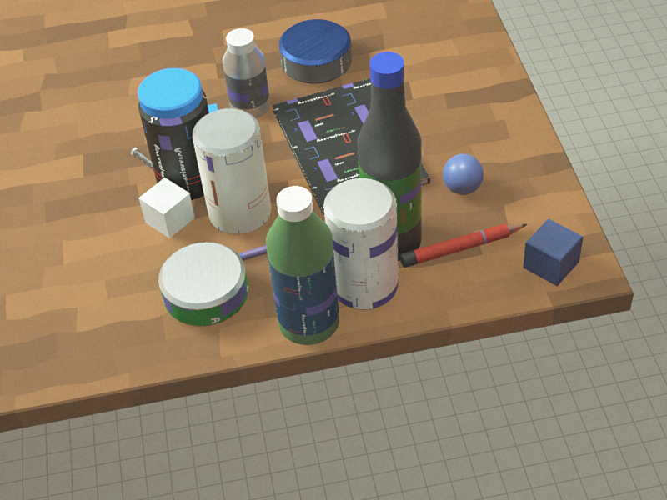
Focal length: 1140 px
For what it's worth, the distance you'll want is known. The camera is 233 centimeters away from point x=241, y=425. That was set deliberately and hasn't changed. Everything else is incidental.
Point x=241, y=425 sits 233 centimeters from the camera.
